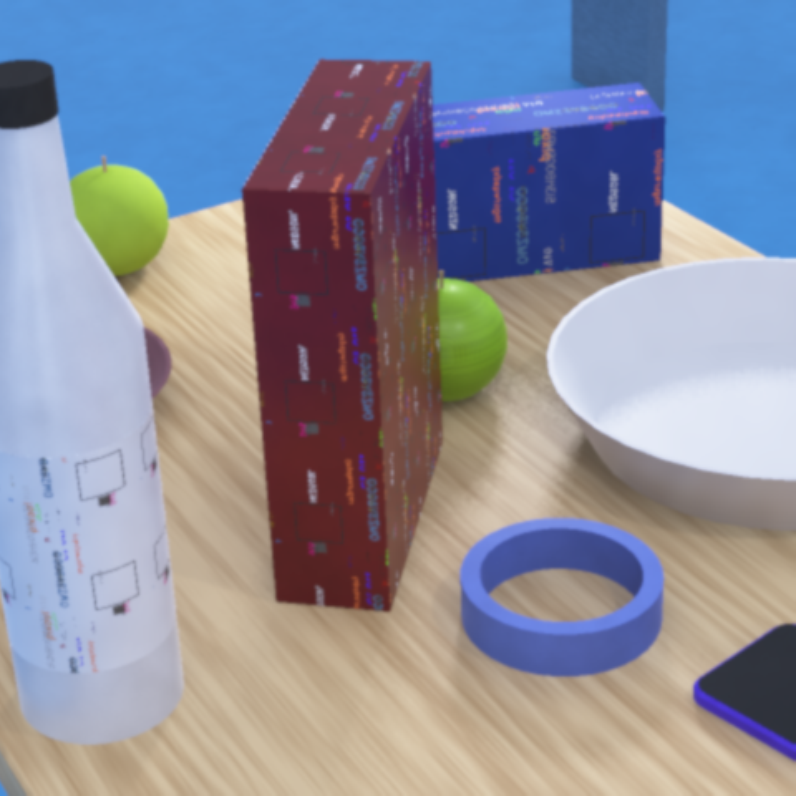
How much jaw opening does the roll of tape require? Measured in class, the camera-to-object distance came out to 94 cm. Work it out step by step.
Depth ≈ 94.0 cm, as given
Endpoints: (461, 597), (662, 597)
Size in pixels = 662 - 461 = 201 px
Focal length ≈ 1980 px
Real size = depth * size in pixels / focal length = 94.0 * 201 / 1980 = 9.5 cm
